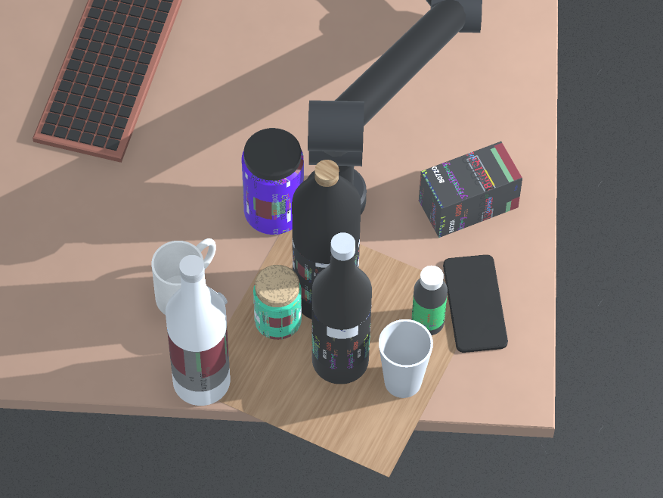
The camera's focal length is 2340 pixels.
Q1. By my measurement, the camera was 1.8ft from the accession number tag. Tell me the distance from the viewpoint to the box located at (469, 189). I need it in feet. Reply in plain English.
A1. Its depth is about 10.4ft.

